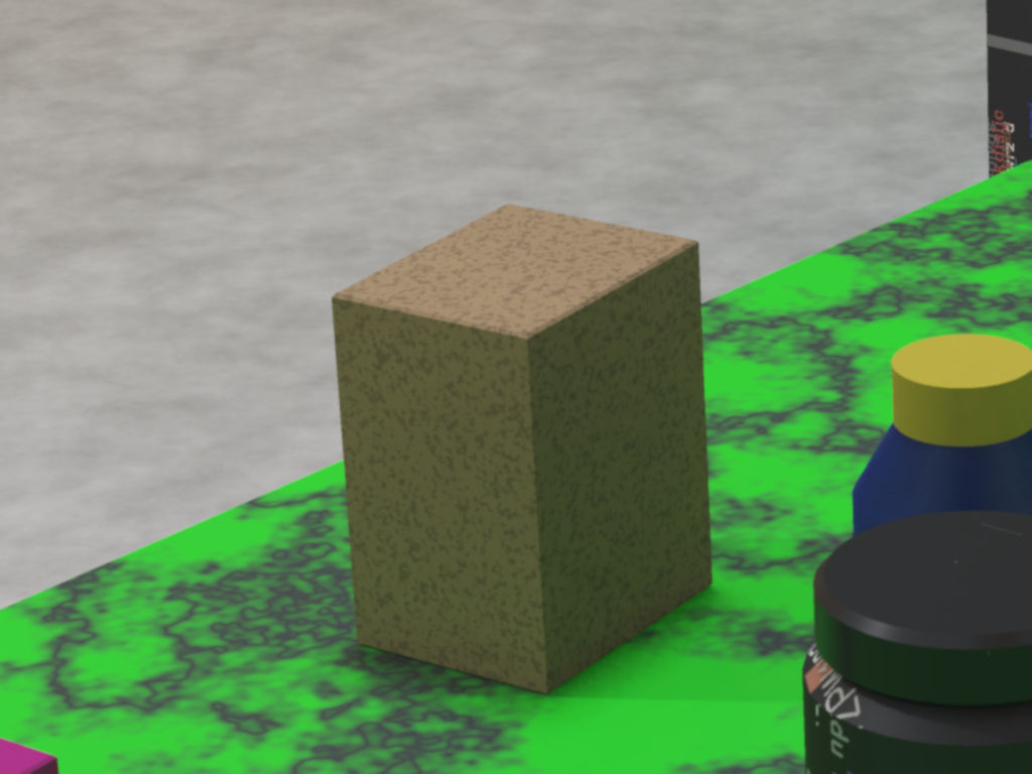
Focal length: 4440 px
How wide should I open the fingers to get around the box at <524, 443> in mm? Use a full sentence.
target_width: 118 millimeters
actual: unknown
Edge to edge, the box at <524, 443> spans 87 millimeters.
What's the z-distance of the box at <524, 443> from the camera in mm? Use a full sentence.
The camera is separated from the box at <524, 443> by 988 millimeters.
